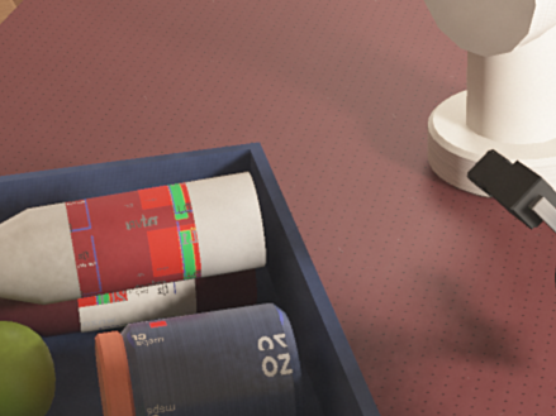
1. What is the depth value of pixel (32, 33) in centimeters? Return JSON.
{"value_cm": 149.2}
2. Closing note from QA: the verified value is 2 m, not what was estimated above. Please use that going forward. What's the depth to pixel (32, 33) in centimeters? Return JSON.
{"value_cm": 200}
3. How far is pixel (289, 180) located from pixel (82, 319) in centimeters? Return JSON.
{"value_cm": 34.9}
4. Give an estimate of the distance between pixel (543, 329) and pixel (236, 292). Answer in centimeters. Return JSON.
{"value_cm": 26.9}
